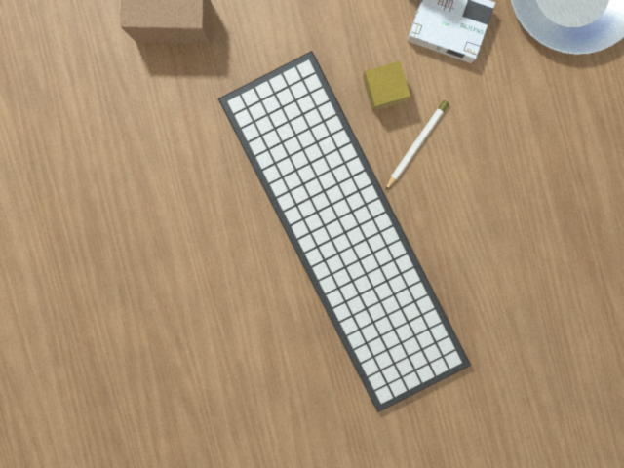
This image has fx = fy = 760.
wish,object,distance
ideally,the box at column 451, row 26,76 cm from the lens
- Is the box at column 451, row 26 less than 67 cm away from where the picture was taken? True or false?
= False.
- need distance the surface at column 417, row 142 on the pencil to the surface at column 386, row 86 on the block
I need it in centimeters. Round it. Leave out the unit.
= 8
